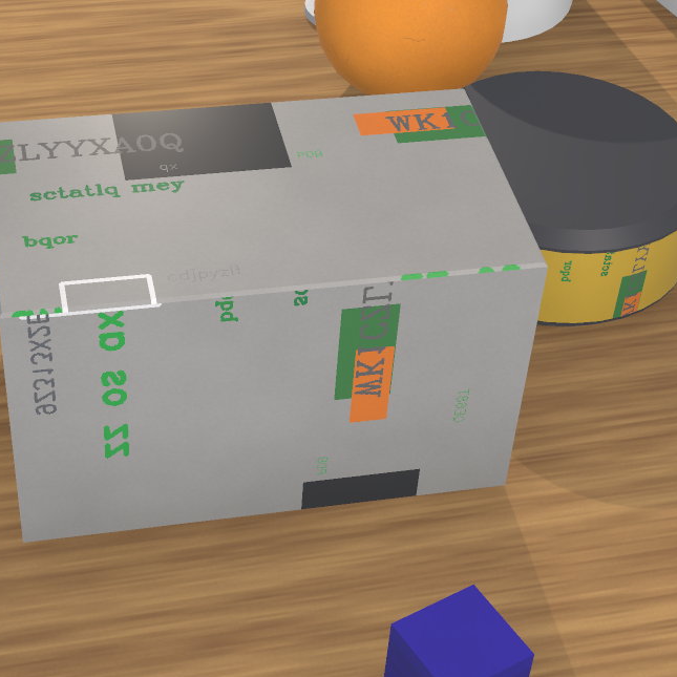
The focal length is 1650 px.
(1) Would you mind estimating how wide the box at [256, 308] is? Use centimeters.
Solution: About 12.3 cm across.
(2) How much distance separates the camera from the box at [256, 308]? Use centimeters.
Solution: Looks like 36.3 cm.
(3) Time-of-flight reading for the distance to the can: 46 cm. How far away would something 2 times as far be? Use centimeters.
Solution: That comes to 92 cm.
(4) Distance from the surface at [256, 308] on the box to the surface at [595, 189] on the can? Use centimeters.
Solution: Straight line: 13.8 cm.
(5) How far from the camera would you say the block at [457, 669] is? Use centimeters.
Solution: It's 35.6 cm away.
